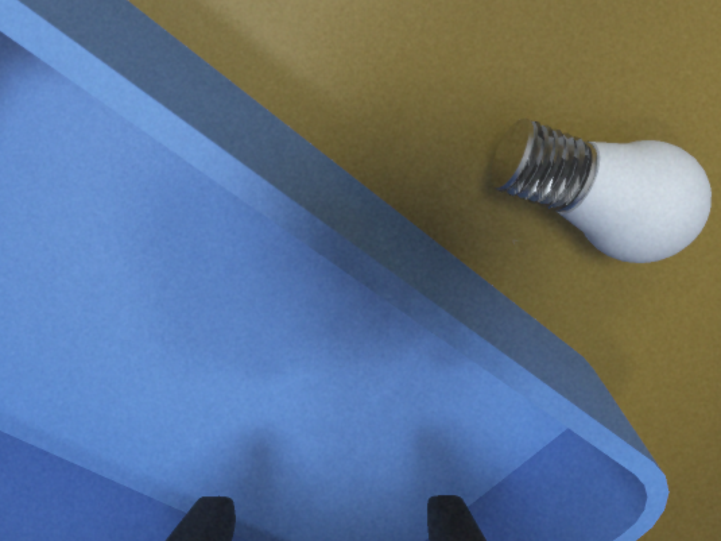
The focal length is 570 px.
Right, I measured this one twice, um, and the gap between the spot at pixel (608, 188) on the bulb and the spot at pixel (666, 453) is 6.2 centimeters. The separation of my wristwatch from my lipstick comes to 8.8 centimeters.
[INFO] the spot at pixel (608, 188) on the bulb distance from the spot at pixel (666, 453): 6.2 centimeters
